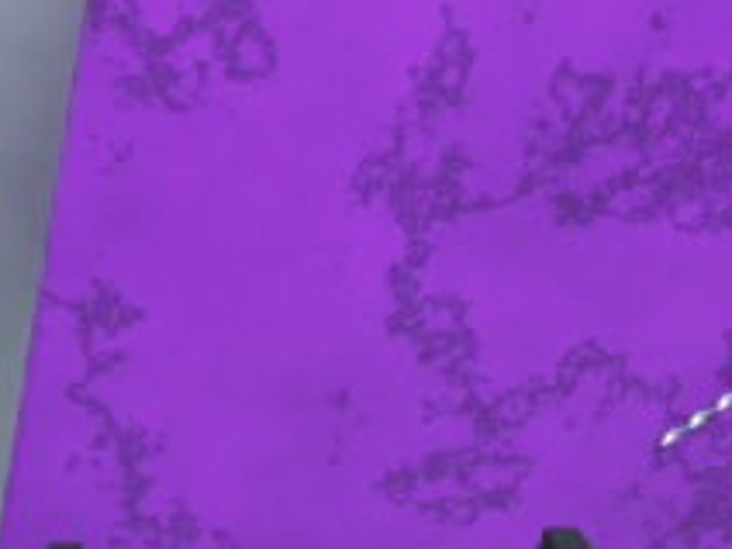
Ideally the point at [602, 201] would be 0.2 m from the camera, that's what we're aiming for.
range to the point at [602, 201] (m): 0.249
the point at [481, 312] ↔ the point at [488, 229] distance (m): 0.026
